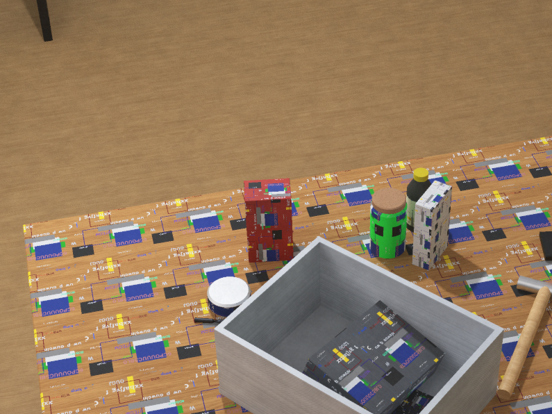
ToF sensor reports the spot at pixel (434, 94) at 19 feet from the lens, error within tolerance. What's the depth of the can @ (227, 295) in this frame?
Around 10.8 feet
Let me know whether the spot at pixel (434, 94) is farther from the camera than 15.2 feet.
Yes
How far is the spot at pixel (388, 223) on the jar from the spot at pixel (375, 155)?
Around 7 feet
